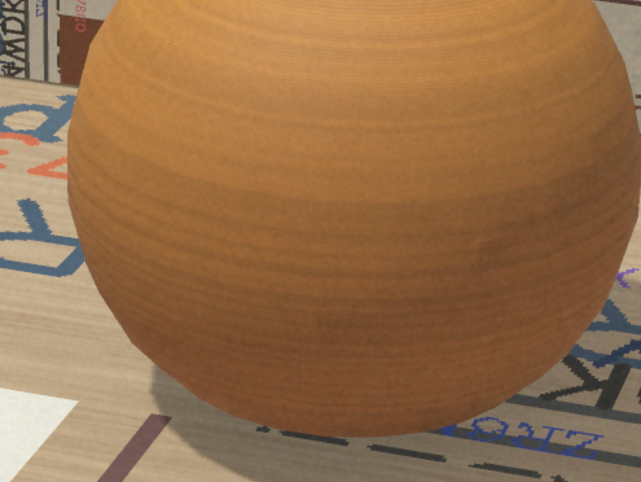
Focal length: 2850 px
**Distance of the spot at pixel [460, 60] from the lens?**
about 14.8 in

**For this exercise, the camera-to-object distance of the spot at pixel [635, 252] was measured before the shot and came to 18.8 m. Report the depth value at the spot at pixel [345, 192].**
about 14.6 in

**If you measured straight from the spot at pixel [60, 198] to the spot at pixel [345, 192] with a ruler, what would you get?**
about 5.1 in

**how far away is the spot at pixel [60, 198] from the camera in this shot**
about 19.4 in

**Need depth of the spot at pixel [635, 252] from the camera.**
Roughly 18.8 in. The 18.8 m figure must have the wrong number or unit.

